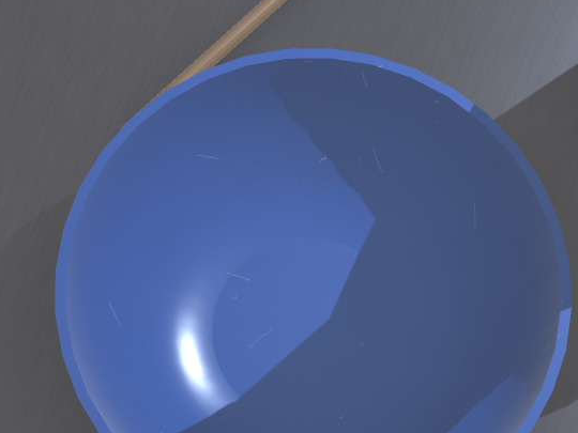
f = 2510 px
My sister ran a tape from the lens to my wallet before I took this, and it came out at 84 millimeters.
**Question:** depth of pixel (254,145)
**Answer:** Estimated at 746 millimeters.

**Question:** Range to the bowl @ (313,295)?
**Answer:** The bowl @ (313,295) sits about 748 millimeters away.

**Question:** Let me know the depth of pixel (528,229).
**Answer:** The camera is 721 millimeters from pixel (528,229).

